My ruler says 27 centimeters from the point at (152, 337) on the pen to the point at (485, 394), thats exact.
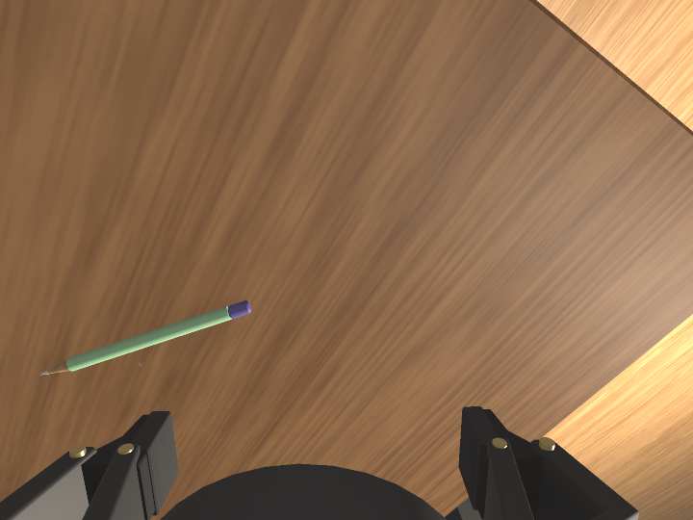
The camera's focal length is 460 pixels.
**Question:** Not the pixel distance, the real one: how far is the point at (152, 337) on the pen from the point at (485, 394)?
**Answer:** 27 centimeters

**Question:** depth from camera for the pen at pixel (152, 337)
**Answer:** It's 25 centimeters away.

